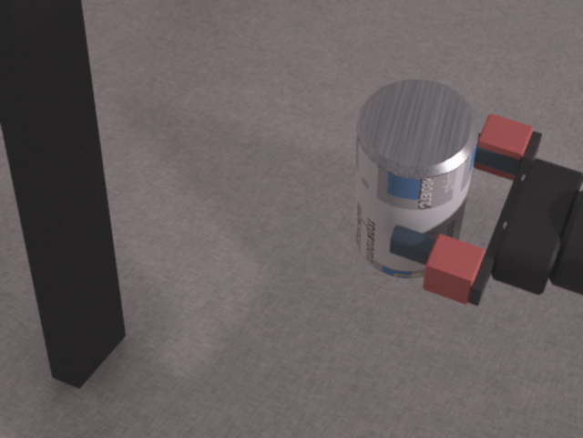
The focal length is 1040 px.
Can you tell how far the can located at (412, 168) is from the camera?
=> 54.7 centimeters.
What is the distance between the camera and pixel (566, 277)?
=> 57.2 centimeters.
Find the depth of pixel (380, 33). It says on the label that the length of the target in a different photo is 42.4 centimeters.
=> 255.5 centimeters.
